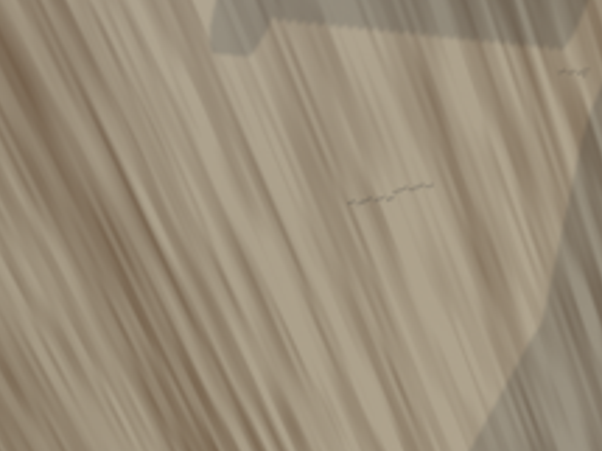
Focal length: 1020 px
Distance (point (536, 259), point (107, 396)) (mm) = 64
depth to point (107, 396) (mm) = 145
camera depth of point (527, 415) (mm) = 152
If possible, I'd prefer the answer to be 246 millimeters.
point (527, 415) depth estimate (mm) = 152
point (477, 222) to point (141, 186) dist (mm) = 47
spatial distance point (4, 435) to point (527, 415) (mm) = 77
